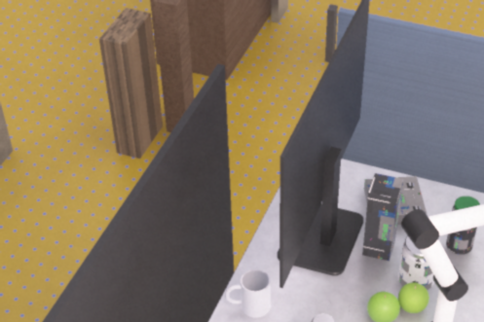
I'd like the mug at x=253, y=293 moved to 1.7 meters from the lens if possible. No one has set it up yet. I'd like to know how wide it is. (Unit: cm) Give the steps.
Depth ≈ 220.4 cm
Endpoints: (241, 306), (269, 278)
Apparent size = √((269 - 241)² + (306 - 278)²) = 40 px
Focal length ≈ 970 px
Physical size = depth × apparent size / focal length = 220.4 × 40 / 970 = 9.1 cm
